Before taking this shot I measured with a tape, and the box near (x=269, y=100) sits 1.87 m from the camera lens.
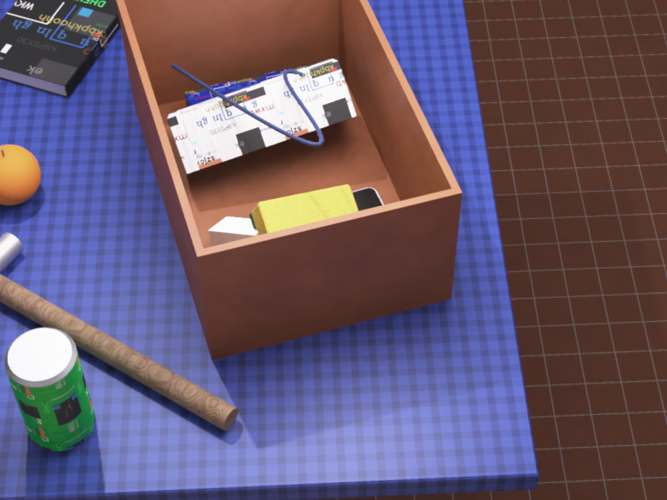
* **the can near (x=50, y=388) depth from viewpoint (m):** 1.56
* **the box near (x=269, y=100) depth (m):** 1.87
